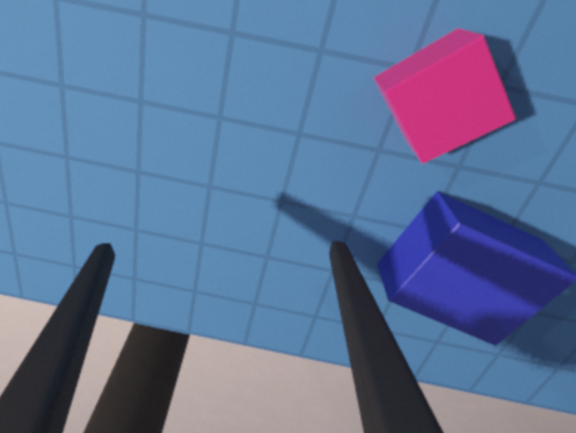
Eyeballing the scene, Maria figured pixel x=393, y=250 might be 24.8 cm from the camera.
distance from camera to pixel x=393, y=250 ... 21.8 cm
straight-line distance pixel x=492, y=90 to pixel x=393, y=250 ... 9.9 cm
